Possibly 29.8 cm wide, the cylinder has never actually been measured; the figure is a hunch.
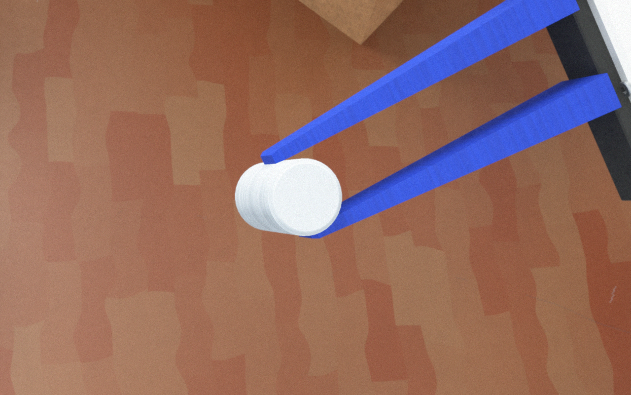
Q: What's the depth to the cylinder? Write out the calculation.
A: True size ≈ 1.9 cm
Endpoints: (288, 160), (288, 233)
Apparent size = 233 - 160 = 73 px
Focal length ≈ 1070 px
Depth = focal length × true size / apparent size = 1070 × 1.9 / 73 = 27.8 cm
